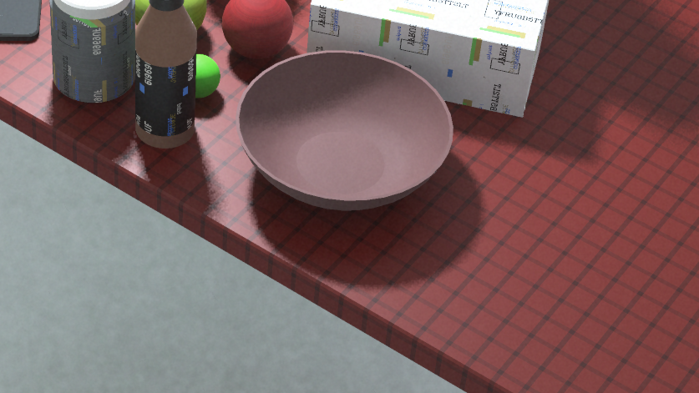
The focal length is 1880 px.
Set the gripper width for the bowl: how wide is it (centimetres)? 19 cm
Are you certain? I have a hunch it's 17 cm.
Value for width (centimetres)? 19 cm
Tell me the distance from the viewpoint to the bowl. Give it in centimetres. 170 cm
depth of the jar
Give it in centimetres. 165 cm
